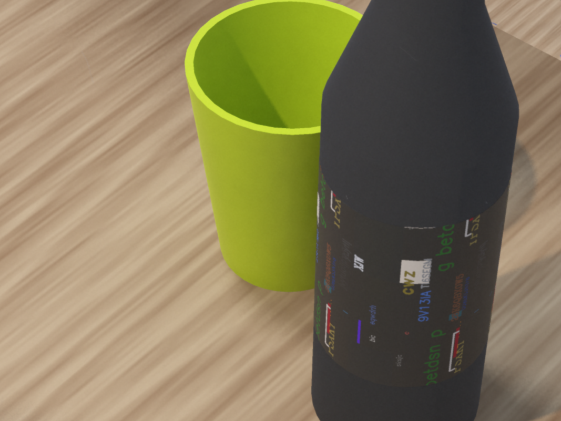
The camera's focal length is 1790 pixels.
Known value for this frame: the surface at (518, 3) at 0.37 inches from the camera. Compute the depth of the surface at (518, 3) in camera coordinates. It looks closer to 75.7 inches, so I'd double-check that 0.37 inches.
